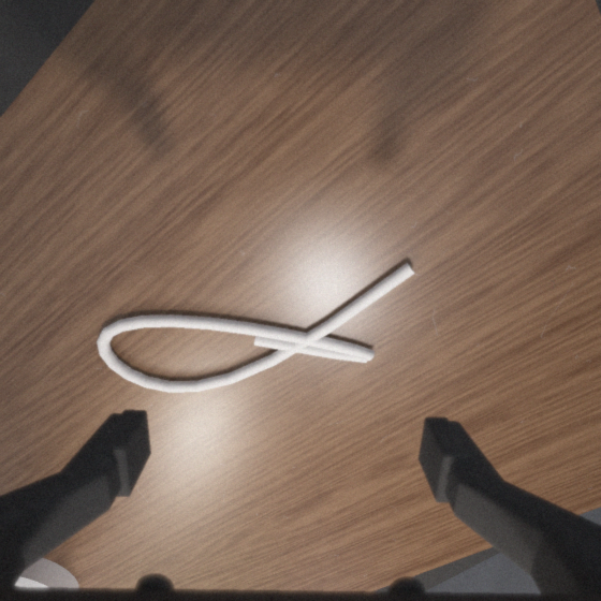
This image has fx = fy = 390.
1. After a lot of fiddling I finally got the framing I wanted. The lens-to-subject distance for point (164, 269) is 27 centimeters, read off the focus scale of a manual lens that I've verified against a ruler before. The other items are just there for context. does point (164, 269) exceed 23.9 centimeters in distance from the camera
Yep.
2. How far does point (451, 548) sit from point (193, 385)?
It comes to 33.5 centimeters.
